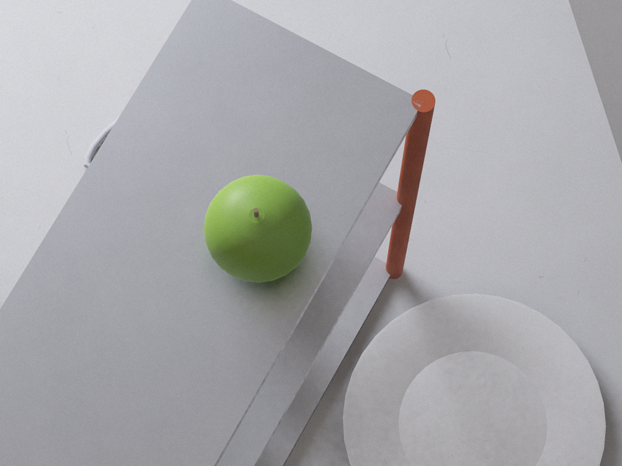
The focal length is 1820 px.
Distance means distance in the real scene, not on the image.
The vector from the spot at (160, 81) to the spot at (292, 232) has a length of 141 millimeters.
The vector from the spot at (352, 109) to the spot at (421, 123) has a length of 46 millimeters.
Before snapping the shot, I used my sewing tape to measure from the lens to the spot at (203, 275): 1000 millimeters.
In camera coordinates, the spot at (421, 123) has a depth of 1043 millimeters.
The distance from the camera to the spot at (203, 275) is 1000 millimeters.
